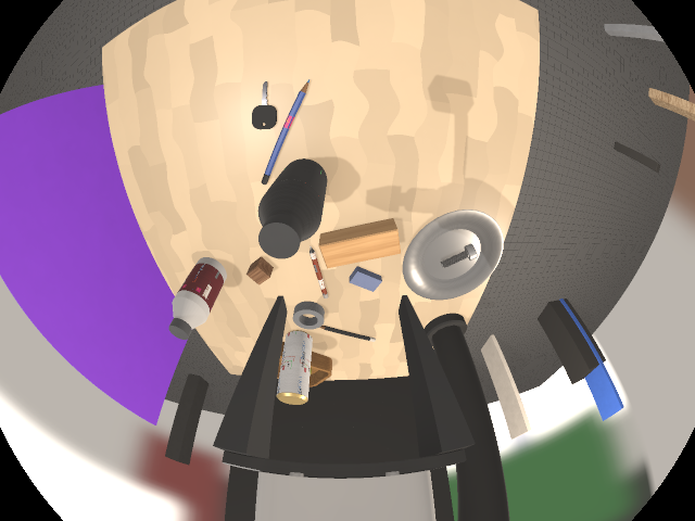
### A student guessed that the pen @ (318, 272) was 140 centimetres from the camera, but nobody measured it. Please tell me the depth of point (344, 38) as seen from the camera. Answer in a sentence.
The camera depth at point (344, 38) is 16.8 centimetres.

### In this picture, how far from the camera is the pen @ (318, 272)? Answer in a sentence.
Along the camera's viewing axis, the pen @ (318, 272) is 34 centimetres out.

